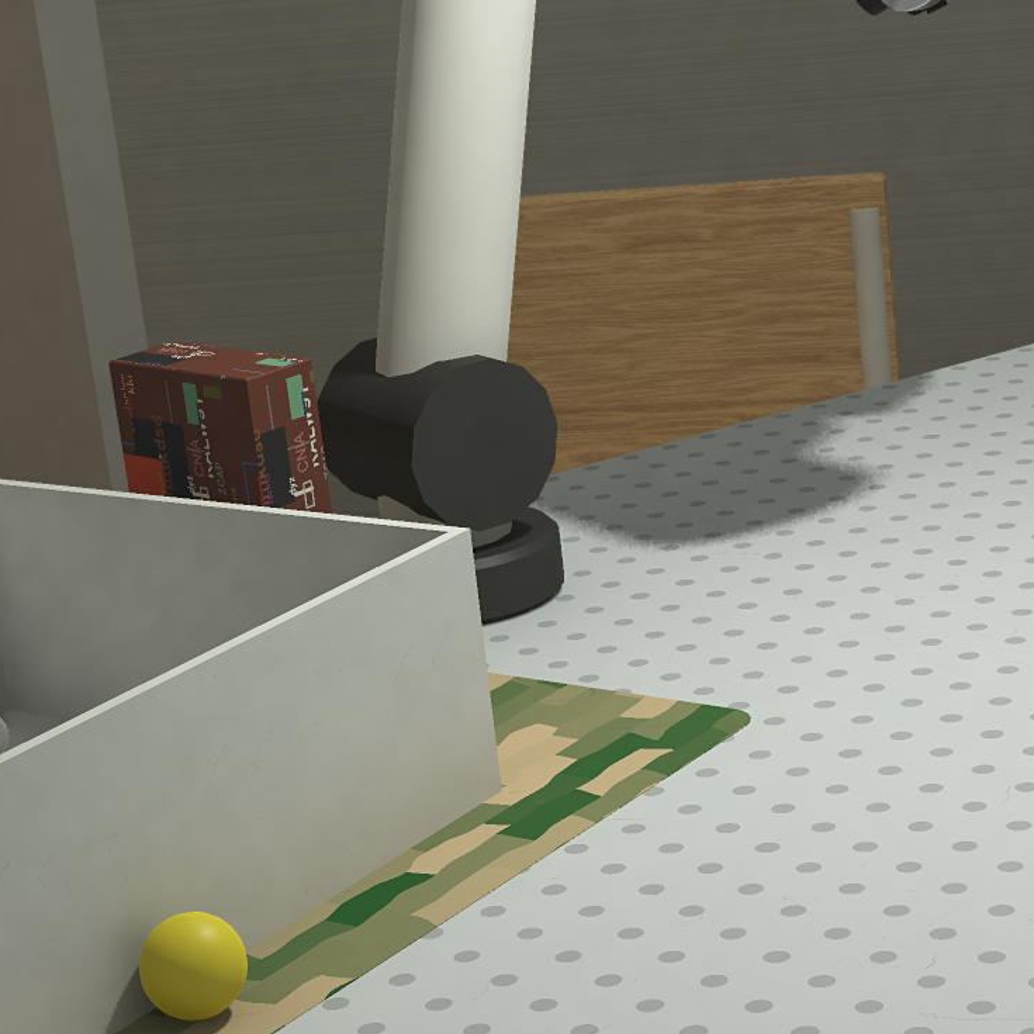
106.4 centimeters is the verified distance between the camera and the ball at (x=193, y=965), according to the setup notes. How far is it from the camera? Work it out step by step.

Depth ≈ 106.4 cm (your figure)
There's nothing to calculate: the depth is 106.4 cm.
